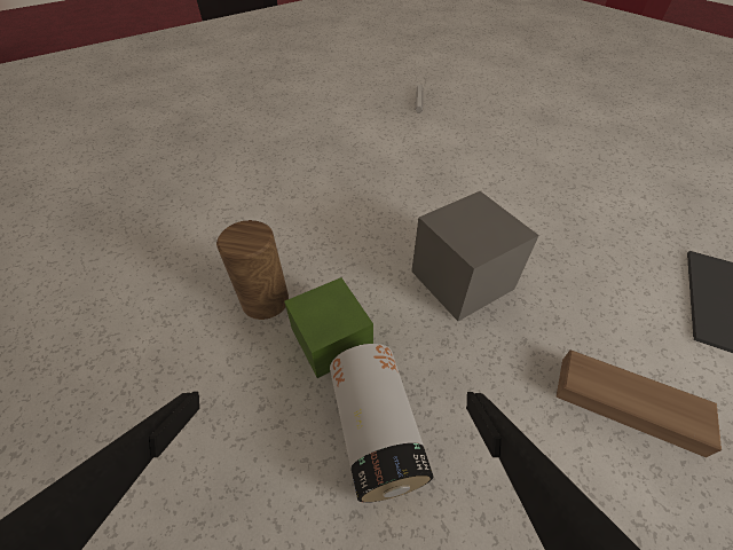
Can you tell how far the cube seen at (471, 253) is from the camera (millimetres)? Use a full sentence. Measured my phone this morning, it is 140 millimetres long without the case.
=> Relative to the camera, the cube seen at (471, 253) sits at a depth of 207 millimetres.
